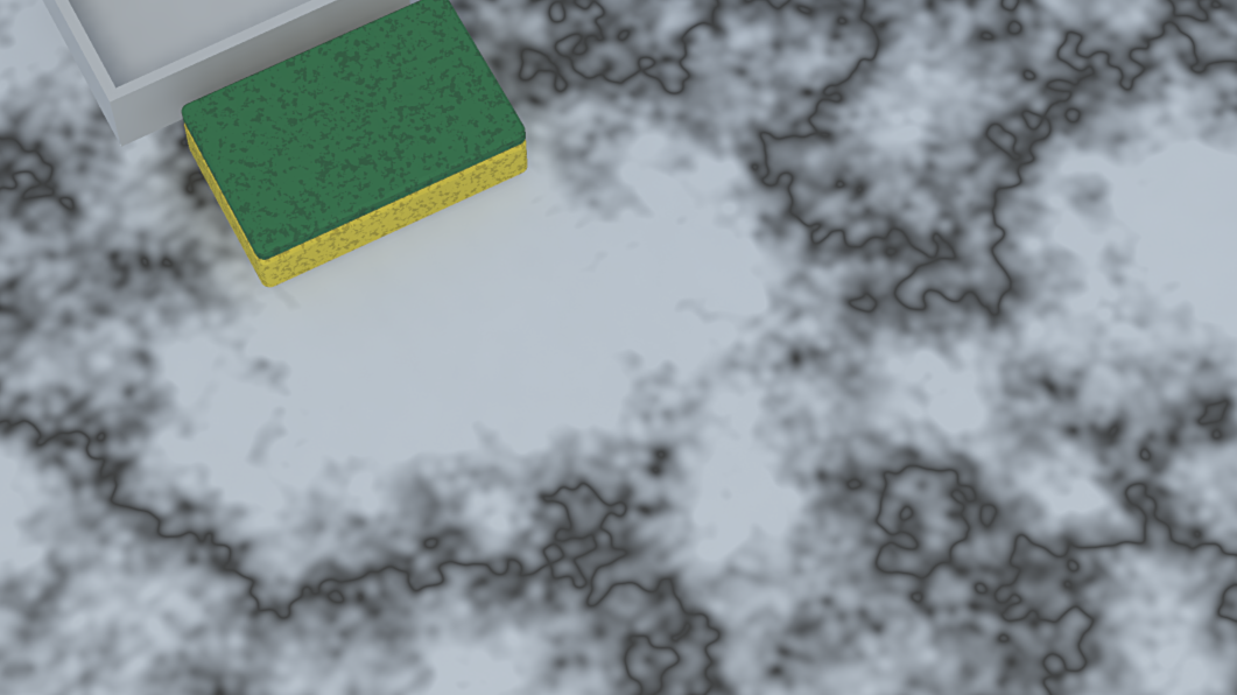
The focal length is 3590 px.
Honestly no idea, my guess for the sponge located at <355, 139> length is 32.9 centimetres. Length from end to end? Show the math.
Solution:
Depth ≈ 107.0 cm
Endpoints: (218, 200), (494, 74)
Size in the image = √((494 - 218)² + (200 - 74)²) = 303 px
Real size = depth · size in the image / focal length = 107.0 · 303 / 3590 = 9.0 cm
